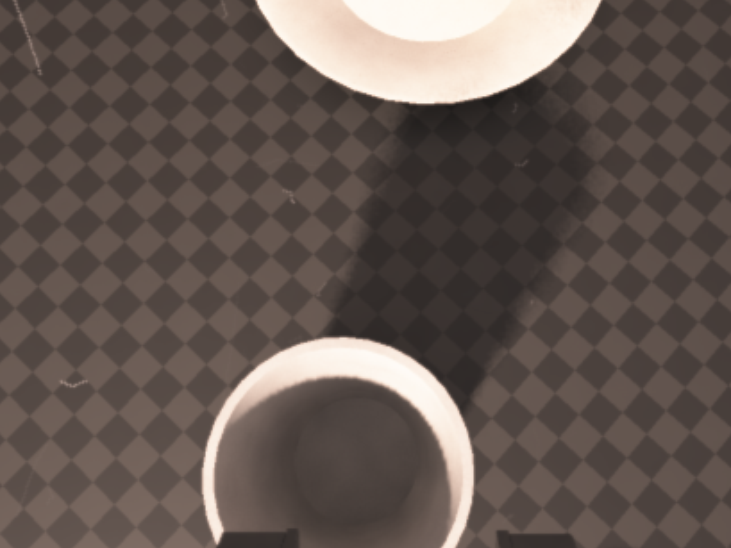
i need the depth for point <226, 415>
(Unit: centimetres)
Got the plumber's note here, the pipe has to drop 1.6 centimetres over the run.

23

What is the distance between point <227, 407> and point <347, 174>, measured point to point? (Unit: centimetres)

14

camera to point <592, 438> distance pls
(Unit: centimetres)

31

